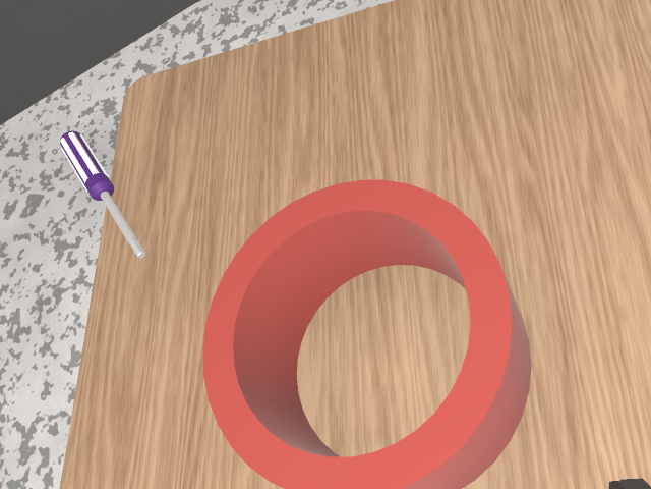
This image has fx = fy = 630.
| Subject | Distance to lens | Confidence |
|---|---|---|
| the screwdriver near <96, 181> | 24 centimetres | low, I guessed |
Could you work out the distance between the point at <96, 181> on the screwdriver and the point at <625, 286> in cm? Approximately 24.1 centimetres.
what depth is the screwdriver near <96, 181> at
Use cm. 31.3 centimetres from the camera.
